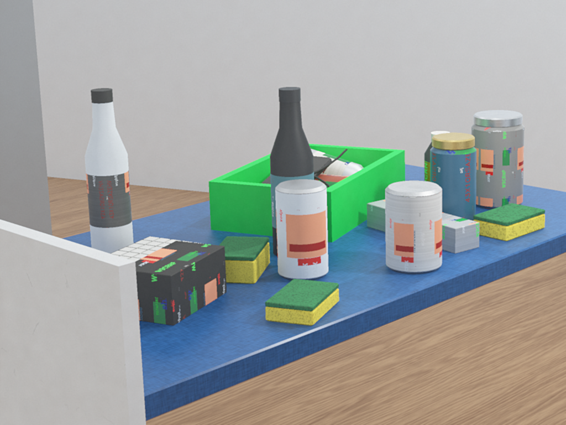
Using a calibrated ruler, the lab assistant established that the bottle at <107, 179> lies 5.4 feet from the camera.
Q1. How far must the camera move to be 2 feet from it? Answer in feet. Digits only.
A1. 3.4

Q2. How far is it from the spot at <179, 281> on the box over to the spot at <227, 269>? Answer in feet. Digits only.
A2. 0.5

